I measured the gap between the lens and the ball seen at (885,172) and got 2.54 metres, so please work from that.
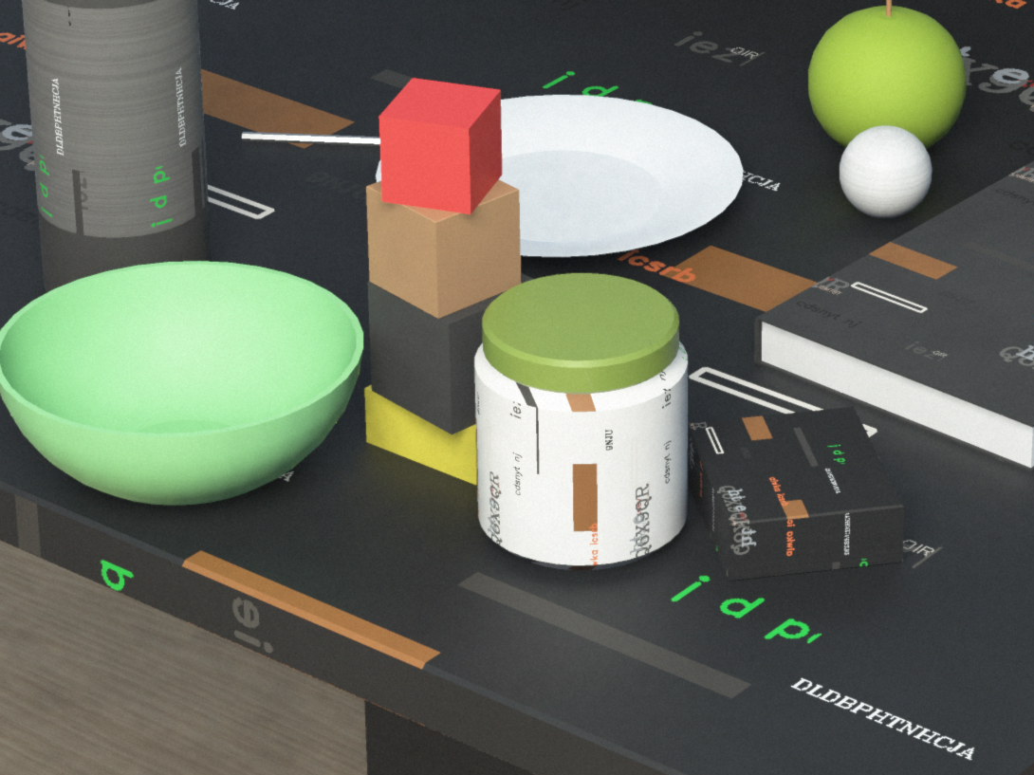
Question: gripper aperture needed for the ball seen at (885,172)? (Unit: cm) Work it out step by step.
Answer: Depth = 254.0 cm (as stated)
Endpoints: (840, 171), (931, 171)
Size in the image = 931 - 840 = 91 px
Focal length: about 4520 px
Physical size = depth * size in the image / focal length = 254.0 * 91 / 4520 = 5.1 cm
